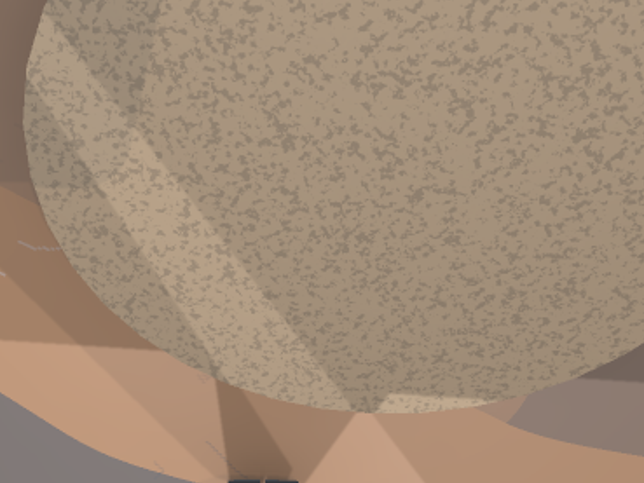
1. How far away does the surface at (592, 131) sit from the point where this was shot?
about 9.5 centimetres
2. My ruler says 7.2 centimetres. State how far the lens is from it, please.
7.2 centimetres
